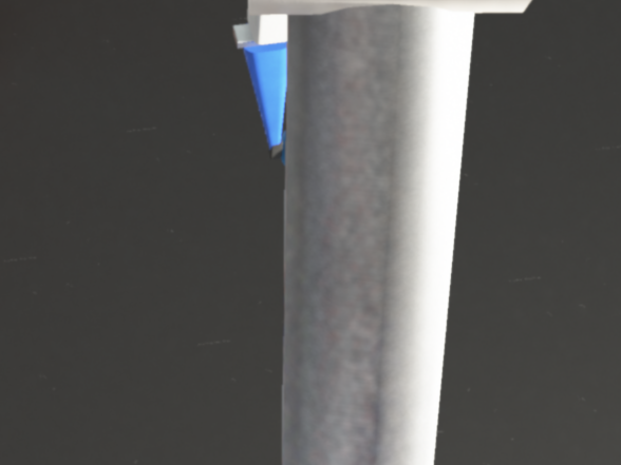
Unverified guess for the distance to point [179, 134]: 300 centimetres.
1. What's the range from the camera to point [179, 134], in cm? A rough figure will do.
Approx. 255 centimetres
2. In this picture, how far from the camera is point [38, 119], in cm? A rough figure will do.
Approx. 256 centimetres
